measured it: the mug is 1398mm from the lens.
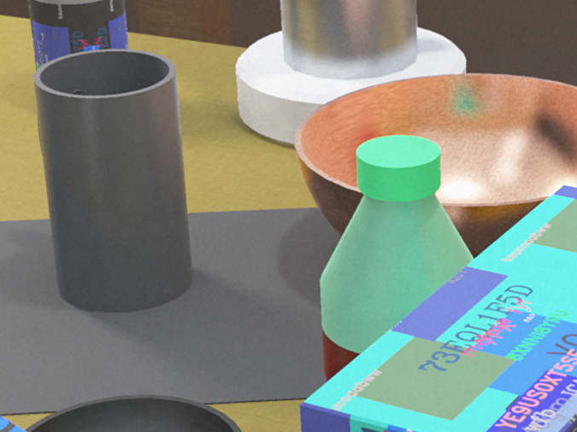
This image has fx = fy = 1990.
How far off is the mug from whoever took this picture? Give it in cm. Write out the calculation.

Distance from the camera = 139.8 cm (from the question)
No estimate is needed, so the answer is 139.8 cm.
